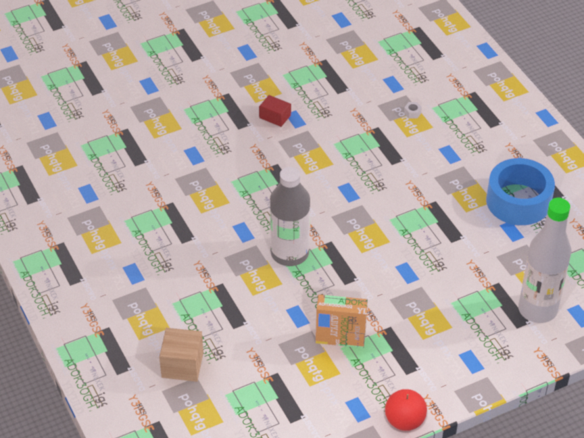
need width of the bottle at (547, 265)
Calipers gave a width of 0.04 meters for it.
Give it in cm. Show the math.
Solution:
Physical size ≈ 4.0 cm (from the question)
No estimate is needed, so the answer is 4.0 cm.
